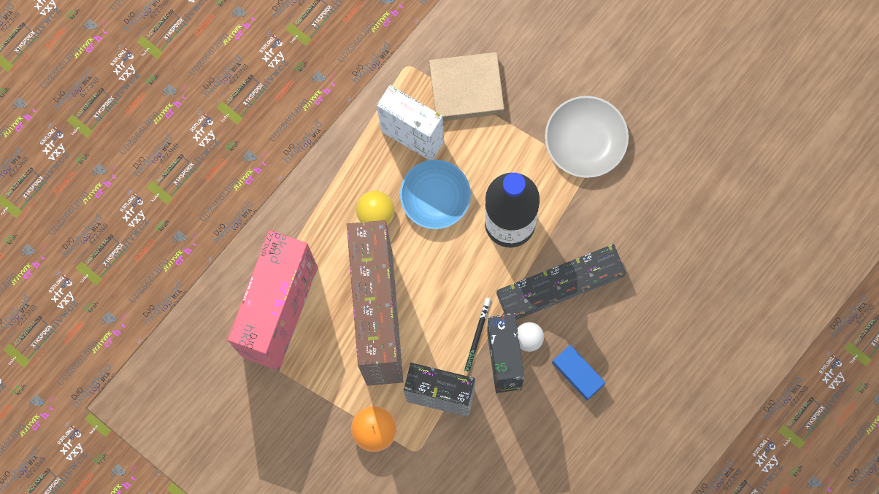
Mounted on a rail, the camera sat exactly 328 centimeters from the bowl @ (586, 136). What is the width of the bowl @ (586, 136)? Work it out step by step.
Distance = 328.0 cm (given)
Opposite edges: (545, 136), (628, 136)
Size in pixels = 628 - 545 = 83 px
Focal length ~ 2210 px
Physical size = distance * size in pixels / focal length = 328.0 * 83 / 2210 = 12.3 cm
